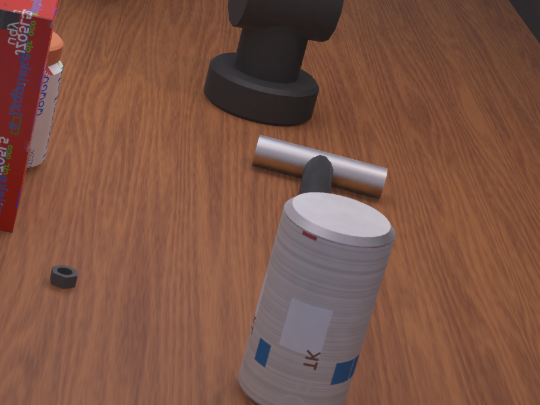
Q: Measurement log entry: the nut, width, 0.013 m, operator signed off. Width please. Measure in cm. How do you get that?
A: Real span ~ 1.3 cm, as given
So the width is 1.3 cm.
